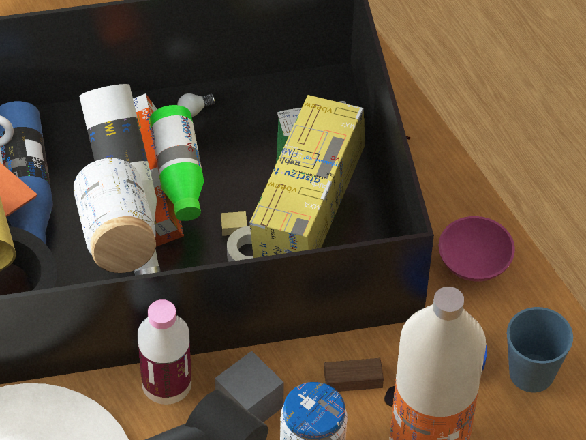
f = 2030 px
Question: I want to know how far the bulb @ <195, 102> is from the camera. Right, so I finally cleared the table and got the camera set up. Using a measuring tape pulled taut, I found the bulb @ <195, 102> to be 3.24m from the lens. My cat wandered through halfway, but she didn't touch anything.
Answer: 3.24m

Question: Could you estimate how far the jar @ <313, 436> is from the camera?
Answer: 2.75m

